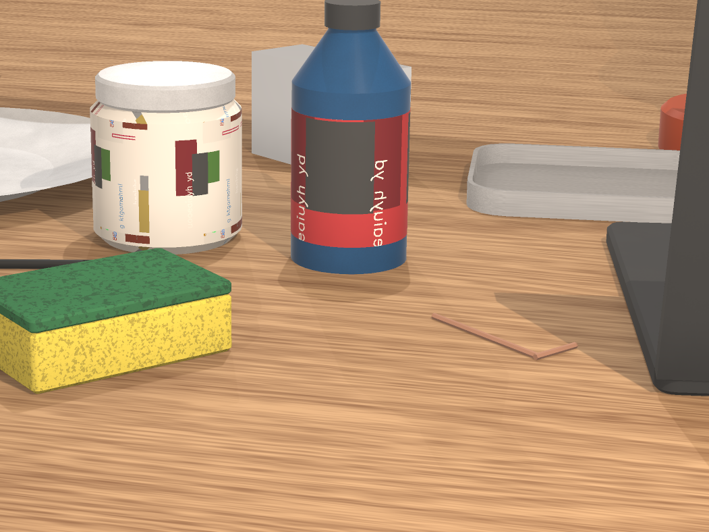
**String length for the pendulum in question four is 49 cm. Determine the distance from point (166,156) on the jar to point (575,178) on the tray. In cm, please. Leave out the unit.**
31.2

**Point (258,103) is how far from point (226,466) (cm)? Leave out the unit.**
52.7

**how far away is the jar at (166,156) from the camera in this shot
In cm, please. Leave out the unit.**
92.6

